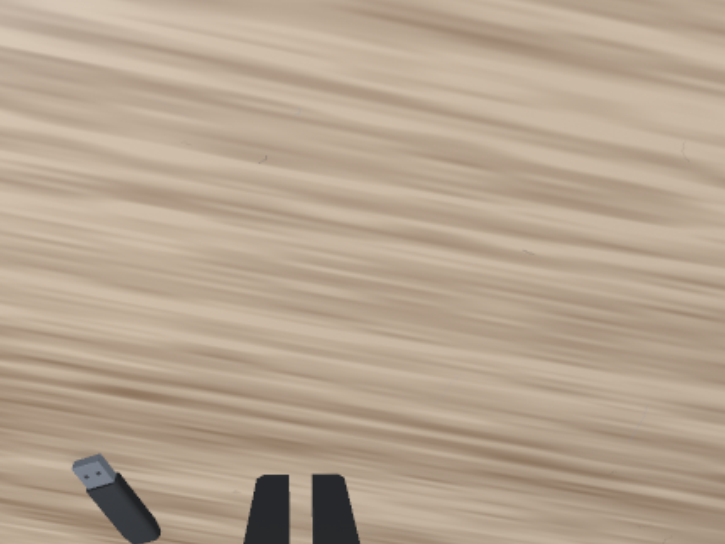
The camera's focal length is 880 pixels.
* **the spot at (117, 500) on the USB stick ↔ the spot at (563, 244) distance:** 7.5 inches
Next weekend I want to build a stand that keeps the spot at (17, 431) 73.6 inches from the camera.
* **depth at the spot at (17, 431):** 12.5 inches
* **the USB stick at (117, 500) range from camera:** 13 inches
